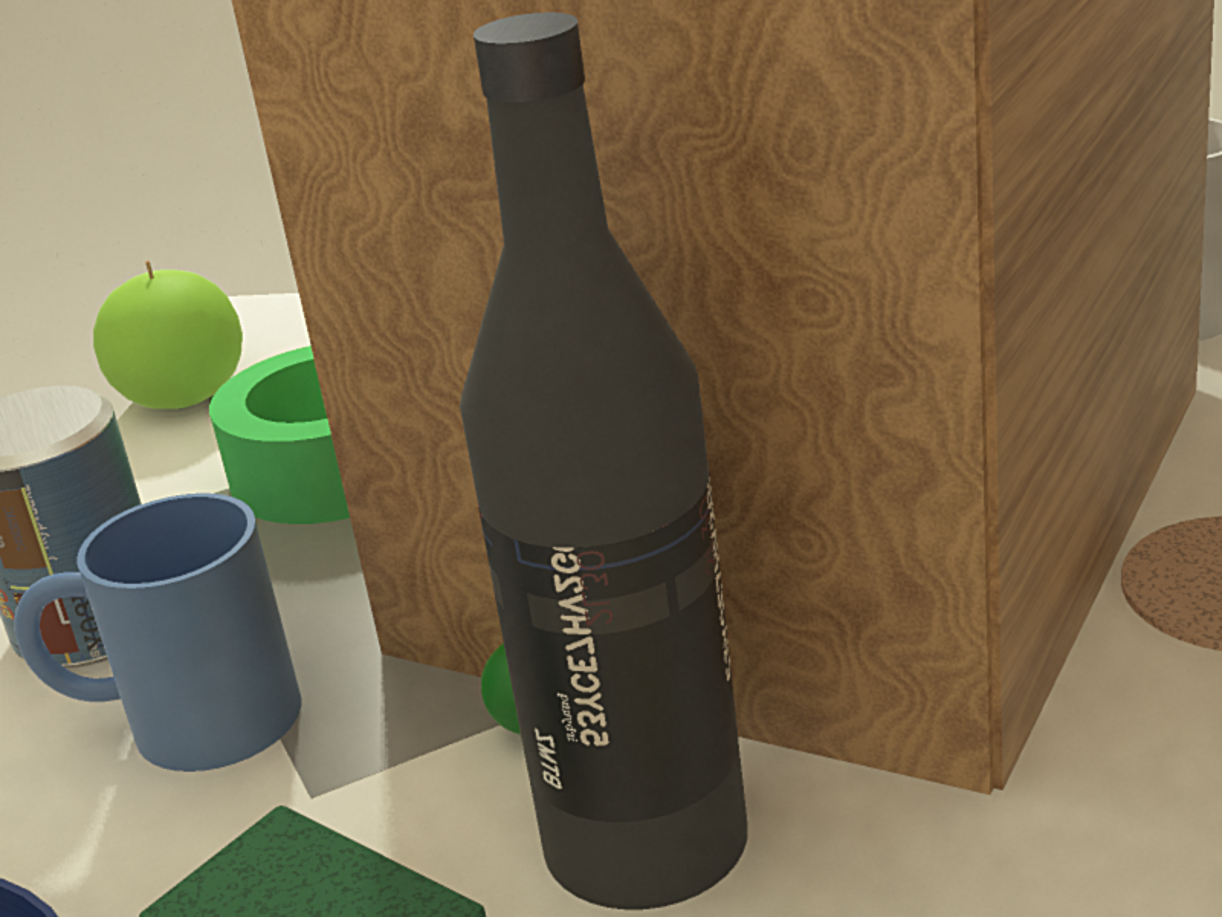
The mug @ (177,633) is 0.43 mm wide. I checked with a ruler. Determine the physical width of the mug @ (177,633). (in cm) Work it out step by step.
0.43 mm can't be right, so I'll go by the picture.
Depth ≈ 70.4 cm
Edge pixels: (35, 673), (279, 610)
Span in the image = √((279 − 35)² + (673 − 610)²) = 252 px
Focal length ≈ 1720 px
Physical span = depth × span in the image / focal length = 70.4 × 252 / 1720 = 10.3 cm
